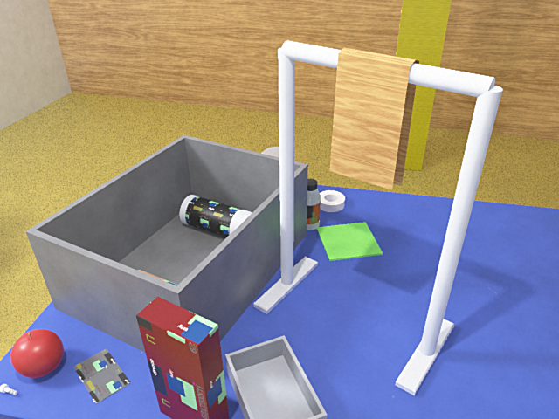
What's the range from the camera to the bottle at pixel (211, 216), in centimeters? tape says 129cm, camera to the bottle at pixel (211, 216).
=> 129
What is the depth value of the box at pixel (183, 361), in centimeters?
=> 73.6
